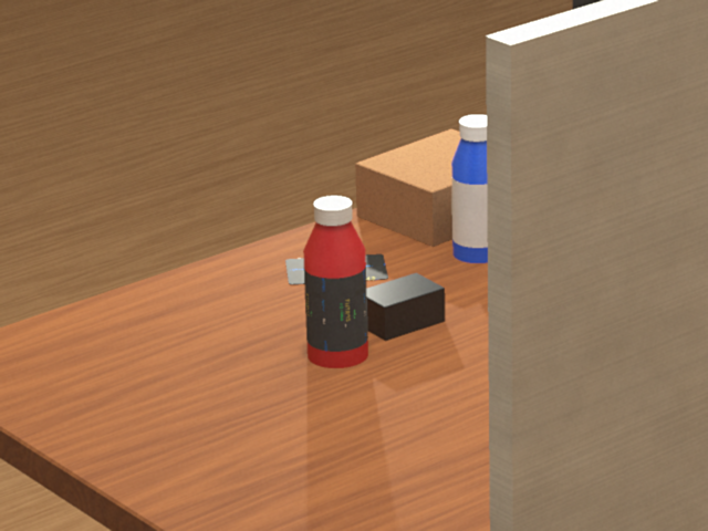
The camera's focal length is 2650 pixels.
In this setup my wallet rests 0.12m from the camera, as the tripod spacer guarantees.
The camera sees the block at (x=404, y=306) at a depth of 2.17m.
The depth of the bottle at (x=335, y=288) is 2.09m.
